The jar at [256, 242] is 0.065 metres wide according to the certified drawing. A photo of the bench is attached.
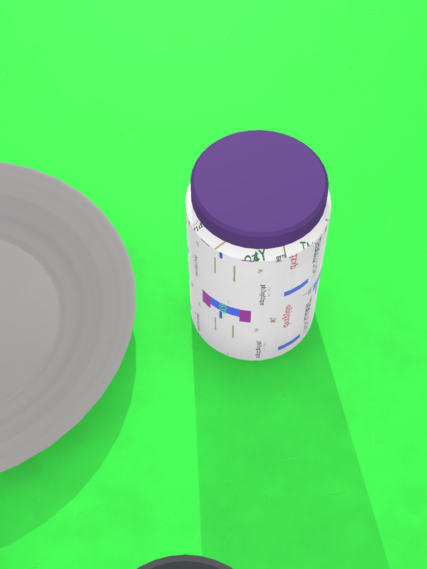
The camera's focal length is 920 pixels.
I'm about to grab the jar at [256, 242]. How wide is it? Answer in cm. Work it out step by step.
True size ≈ 6.5 cm (from the question)
No estimate is needed, so the answer is 6.5 cm.
